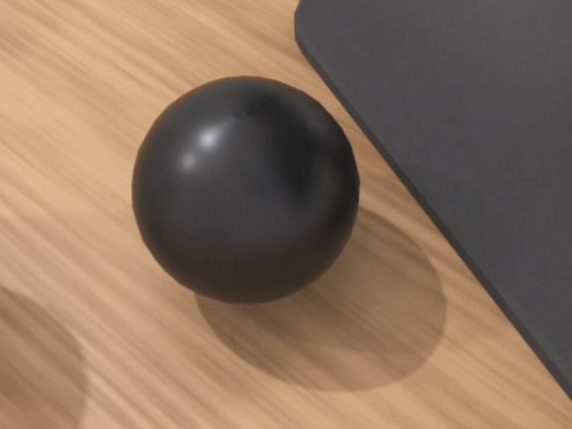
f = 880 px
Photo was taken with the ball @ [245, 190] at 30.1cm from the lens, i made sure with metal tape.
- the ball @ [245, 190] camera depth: 30.1cm
